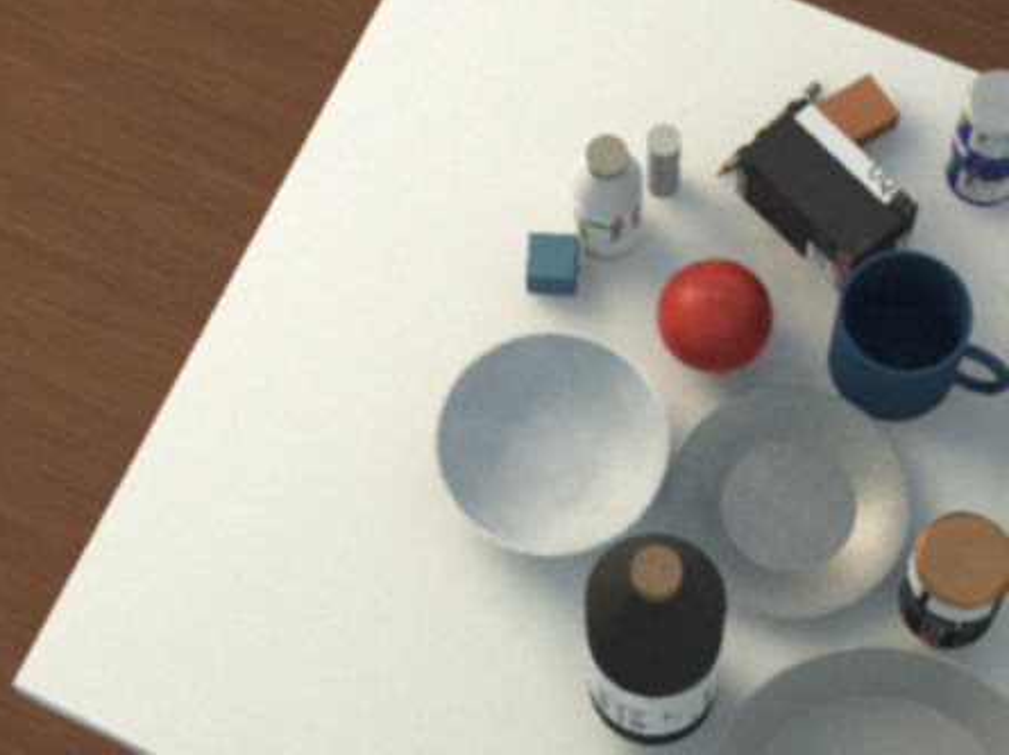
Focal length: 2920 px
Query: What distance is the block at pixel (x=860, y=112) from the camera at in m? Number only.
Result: 2.14
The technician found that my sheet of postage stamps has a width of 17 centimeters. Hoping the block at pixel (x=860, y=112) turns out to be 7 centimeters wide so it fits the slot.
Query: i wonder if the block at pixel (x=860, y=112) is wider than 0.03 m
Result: Yes
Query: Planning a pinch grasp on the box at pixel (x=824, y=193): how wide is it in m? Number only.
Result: 0.09
